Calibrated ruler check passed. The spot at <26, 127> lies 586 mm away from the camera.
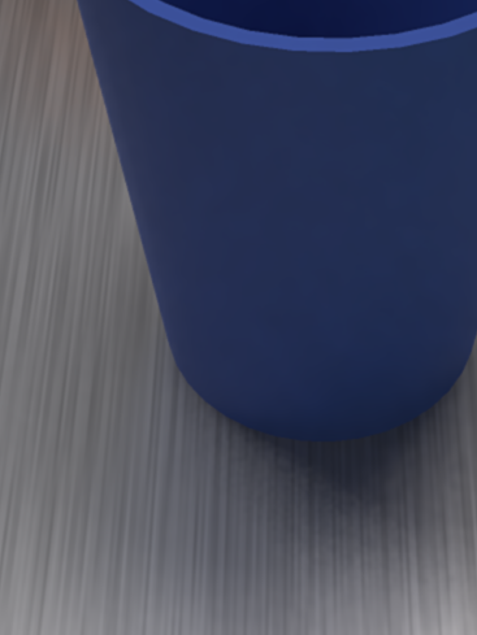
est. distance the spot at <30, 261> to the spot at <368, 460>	121 mm
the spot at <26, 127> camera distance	586 mm
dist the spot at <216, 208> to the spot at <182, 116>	30 mm
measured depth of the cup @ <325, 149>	401 mm
